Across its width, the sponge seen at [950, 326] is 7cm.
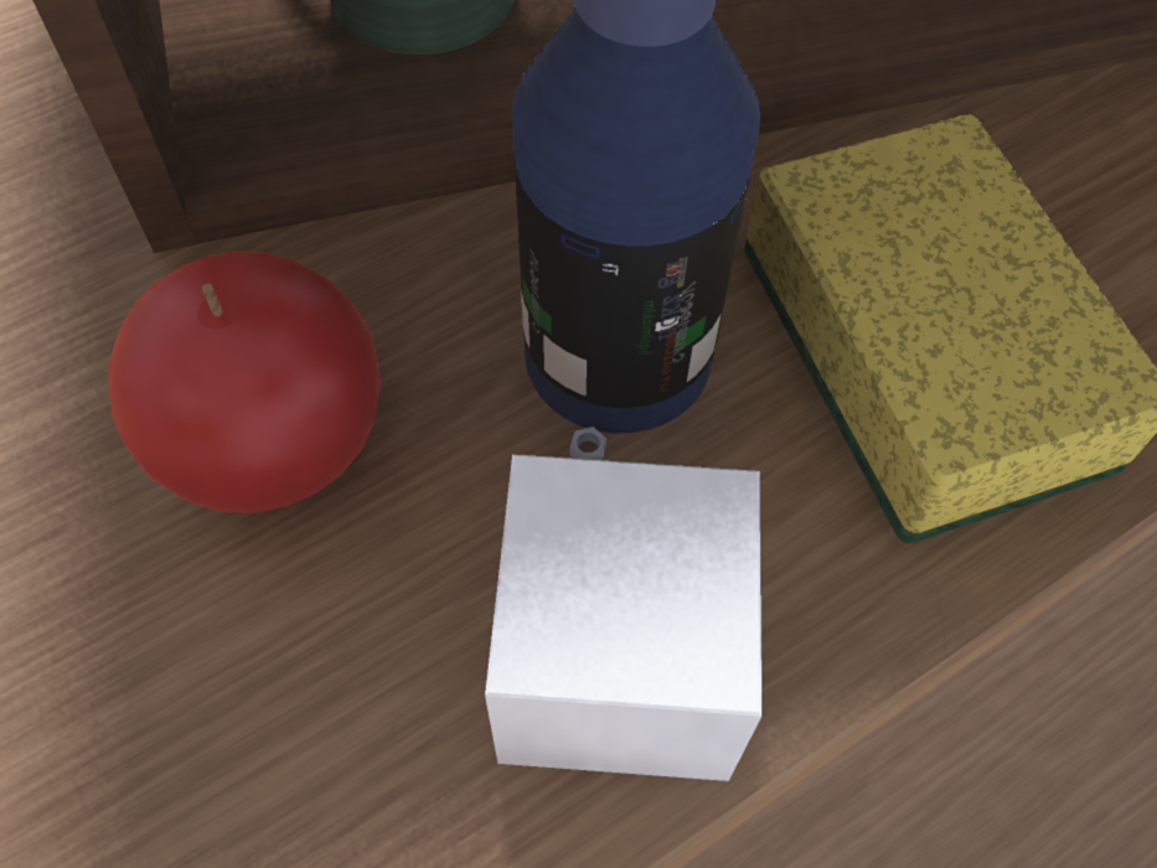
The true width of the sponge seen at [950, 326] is 7cm.
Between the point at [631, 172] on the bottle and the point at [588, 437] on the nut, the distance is 9cm.
